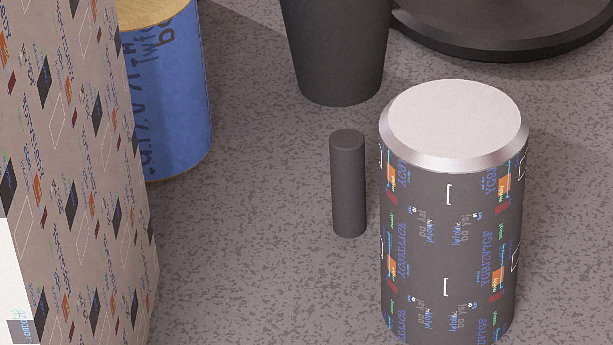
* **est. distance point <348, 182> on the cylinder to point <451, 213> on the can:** 0.113 m
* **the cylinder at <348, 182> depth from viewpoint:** 0.646 m
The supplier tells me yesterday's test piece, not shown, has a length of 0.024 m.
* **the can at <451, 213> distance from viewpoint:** 0.542 m
